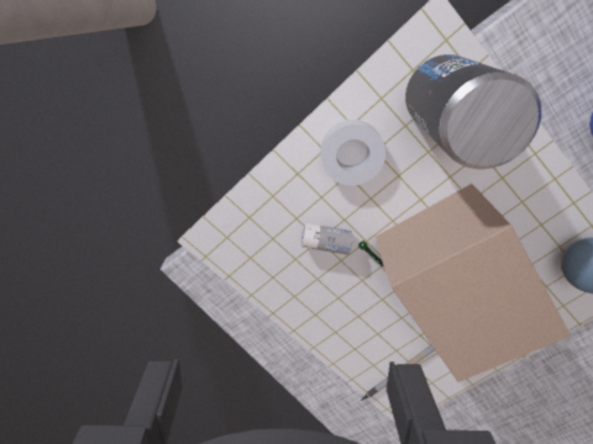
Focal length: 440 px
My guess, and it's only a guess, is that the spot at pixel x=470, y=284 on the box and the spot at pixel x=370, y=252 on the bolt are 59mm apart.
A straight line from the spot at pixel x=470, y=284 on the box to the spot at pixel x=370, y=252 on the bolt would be 115mm long.
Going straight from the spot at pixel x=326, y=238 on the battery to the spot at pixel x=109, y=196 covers 1008mm.
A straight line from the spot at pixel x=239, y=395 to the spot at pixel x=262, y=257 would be 1288mm long.
